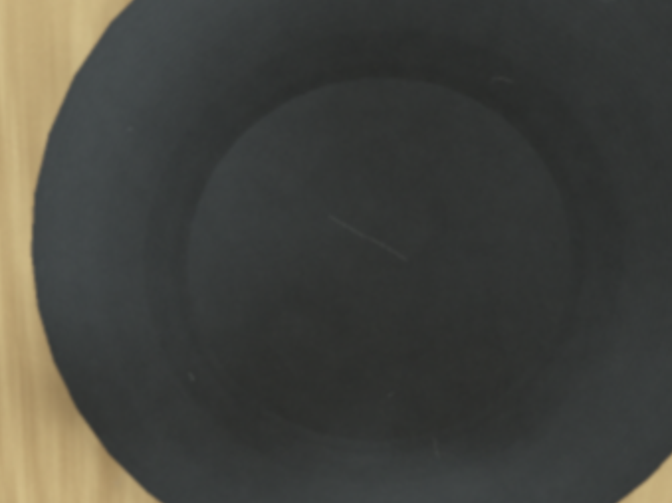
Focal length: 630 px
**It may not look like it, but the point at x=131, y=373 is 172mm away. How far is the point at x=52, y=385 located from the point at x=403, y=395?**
~108mm.

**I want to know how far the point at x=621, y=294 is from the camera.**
~171mm.

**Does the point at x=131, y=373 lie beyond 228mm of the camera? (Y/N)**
N.

